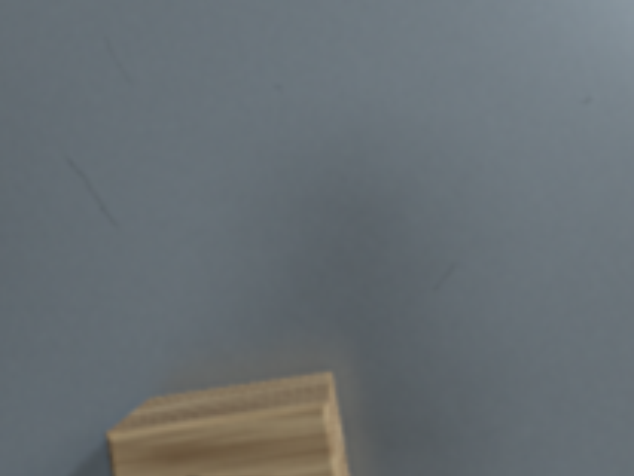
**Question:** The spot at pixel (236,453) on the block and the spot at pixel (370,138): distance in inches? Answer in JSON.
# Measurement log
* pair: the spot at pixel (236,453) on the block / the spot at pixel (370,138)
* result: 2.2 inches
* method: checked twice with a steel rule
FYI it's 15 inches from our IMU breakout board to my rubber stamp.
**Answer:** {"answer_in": 2.2}

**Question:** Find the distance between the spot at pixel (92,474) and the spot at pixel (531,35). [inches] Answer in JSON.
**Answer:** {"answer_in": 4}

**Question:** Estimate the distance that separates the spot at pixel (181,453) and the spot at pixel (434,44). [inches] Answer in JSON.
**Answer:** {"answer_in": 3}

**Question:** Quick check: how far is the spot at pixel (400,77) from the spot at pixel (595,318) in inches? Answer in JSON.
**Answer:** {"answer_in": 1.9}

